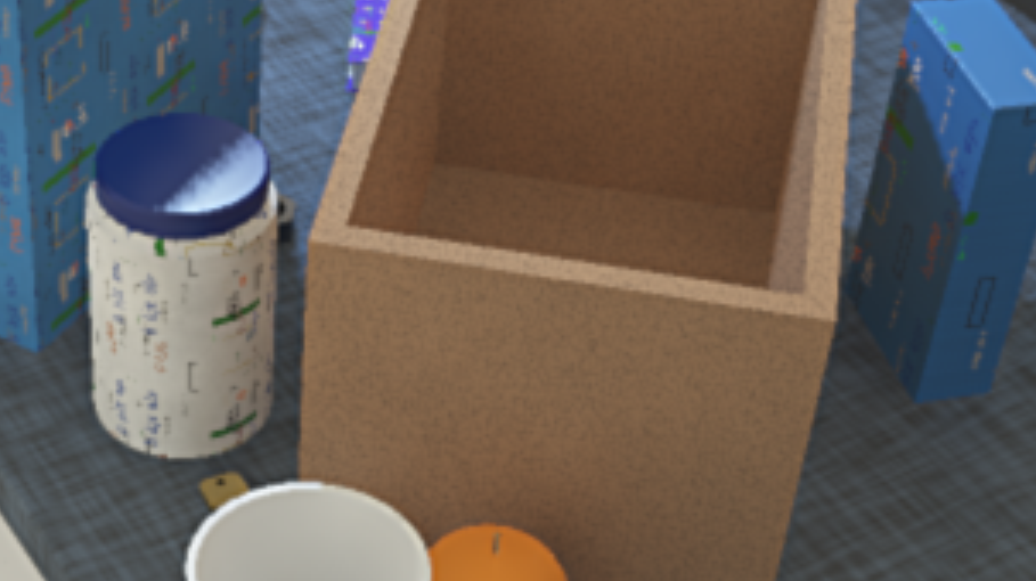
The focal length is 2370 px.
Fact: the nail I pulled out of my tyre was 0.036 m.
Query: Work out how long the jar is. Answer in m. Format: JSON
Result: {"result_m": 0.151}
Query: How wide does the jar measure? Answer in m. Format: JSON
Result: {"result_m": 0.077}
